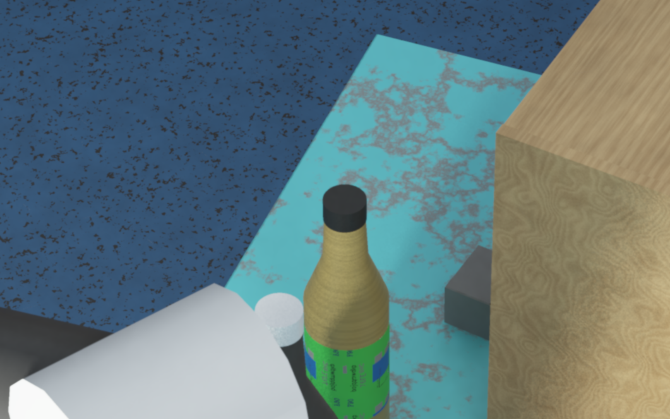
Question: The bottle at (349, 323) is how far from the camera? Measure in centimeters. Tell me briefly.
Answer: The distance from the camera to the bottle at (349, 323) is 209 cm.

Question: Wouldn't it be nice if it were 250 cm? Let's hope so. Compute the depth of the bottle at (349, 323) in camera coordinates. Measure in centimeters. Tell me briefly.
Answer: Measured from the camera, the bottle at (349, 323) is 209 cm away.

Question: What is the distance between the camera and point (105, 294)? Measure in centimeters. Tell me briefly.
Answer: The camera is separated from point (105, 294) by 334 cm.

